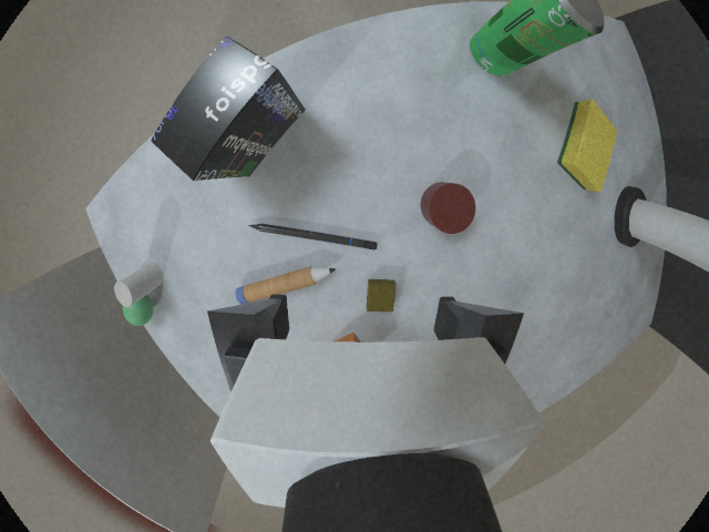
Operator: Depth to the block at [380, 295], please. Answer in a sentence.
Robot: I'd estimate 9.6 inches.
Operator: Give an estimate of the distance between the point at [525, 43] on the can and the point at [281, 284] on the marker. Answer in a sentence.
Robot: They're about 11.5 inches apart.
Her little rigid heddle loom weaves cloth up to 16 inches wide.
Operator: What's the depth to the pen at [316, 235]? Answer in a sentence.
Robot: Its depth is about 9 inches.
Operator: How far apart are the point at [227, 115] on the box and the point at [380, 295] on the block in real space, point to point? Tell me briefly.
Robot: approx 7.6 inches
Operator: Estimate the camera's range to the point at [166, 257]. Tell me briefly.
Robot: Somewhere near 9.4 inches.
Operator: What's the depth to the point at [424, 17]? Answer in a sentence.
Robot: I'd say 6.4 inches.
